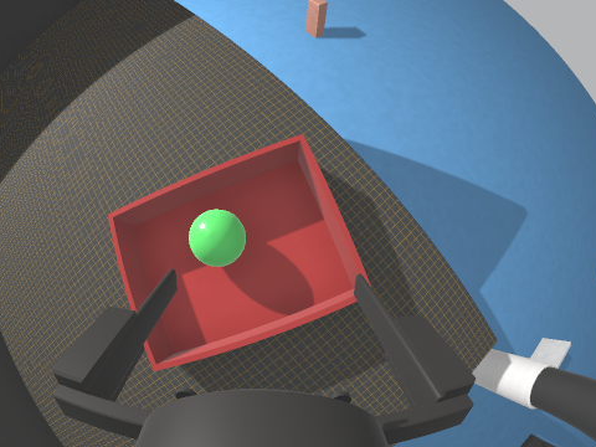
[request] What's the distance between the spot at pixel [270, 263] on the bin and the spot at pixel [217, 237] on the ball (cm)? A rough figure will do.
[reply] Roughly 9 cm.
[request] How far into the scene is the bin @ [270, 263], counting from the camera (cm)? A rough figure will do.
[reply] Roughly 34 cm.
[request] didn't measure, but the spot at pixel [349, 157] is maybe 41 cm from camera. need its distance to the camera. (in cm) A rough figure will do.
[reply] Roughly 37 cm.
